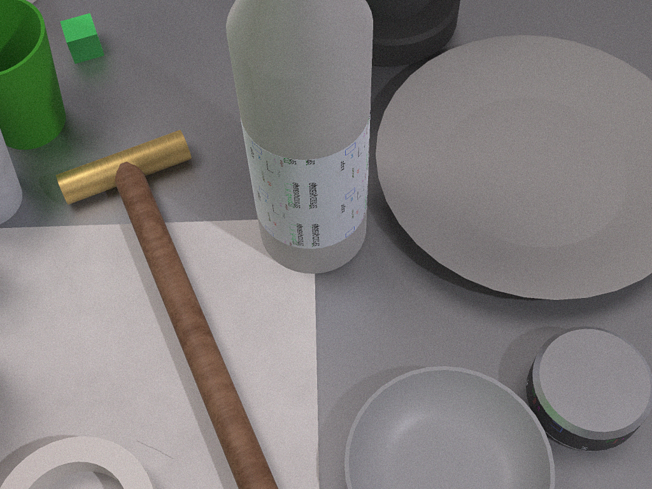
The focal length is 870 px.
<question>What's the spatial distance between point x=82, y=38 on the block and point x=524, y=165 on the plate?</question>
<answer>Approx. 41.4 centimetres.</answer>
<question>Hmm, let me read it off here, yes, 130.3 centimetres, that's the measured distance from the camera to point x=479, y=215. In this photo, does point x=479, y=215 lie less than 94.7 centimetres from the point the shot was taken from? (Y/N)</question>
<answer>N.</answer>
